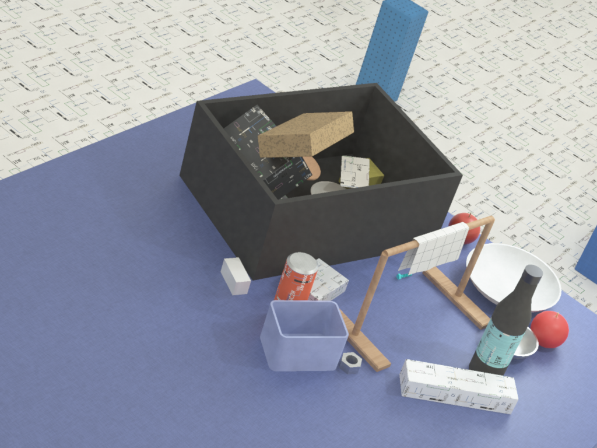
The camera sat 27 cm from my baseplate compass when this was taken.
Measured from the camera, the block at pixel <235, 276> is 204 cm away.
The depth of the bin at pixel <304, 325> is 200 cm.
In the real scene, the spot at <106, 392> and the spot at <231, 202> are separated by 45 cm, point to point.
